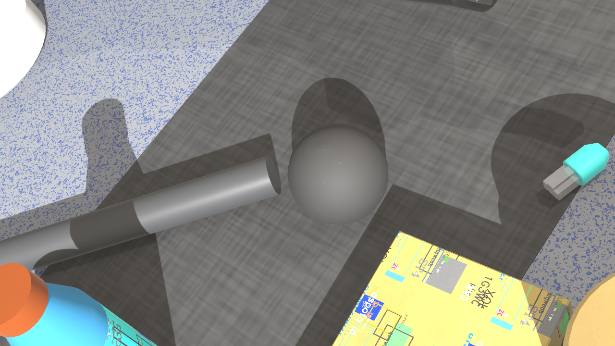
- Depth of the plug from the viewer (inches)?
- 16.8 inches.
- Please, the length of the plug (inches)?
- 1.5 inches.
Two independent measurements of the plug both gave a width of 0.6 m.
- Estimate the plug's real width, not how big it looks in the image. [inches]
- Roughly 0.6 inches. The 0.6 m figure must have the wrong number or unit.
